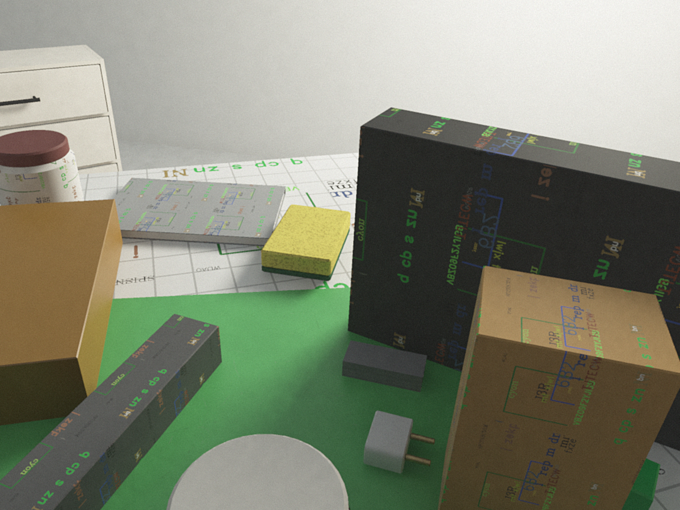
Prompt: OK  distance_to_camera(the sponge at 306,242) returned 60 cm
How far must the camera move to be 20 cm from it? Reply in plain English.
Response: Going by the figure you gave, it's 40 cm.

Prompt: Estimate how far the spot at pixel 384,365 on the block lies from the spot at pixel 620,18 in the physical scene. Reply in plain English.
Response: The direct distance between the spot at pixel 384,365 on the block and the spot at pixel 620,18 works out to 259 cm.

